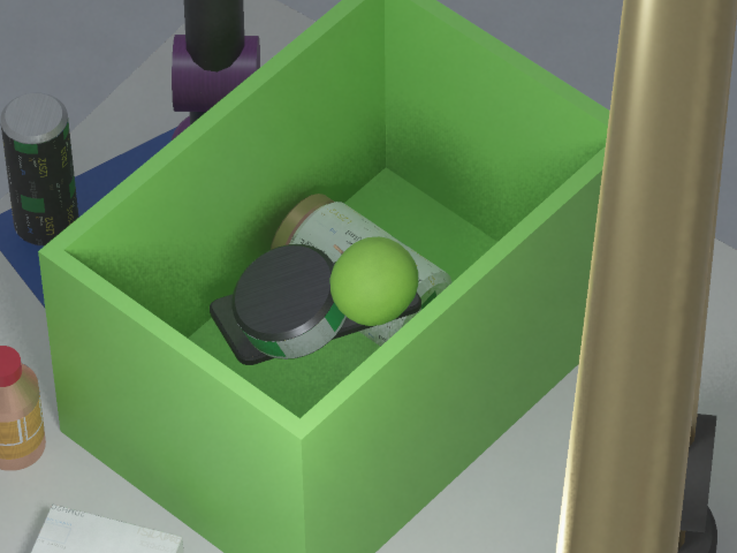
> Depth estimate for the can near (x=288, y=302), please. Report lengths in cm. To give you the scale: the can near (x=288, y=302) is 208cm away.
208cm.
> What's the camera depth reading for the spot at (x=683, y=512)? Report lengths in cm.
About 201cm.
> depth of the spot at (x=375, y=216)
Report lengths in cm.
About 226cm.
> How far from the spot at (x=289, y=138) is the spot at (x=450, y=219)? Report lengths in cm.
About 14cm.
